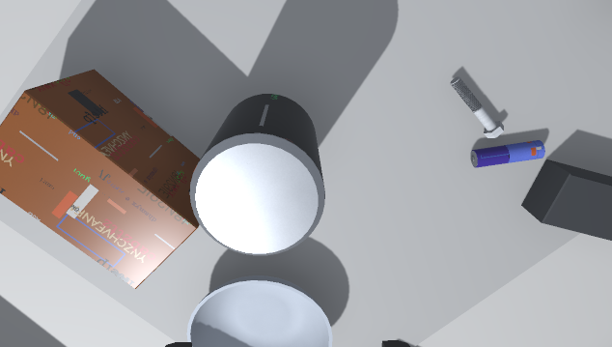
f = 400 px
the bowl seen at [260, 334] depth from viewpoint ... 38.7 centimetres
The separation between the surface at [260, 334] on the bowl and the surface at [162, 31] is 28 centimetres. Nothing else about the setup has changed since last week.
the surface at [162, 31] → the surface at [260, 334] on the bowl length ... 28 centimetres
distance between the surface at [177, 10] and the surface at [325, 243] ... 21.7 centimetres
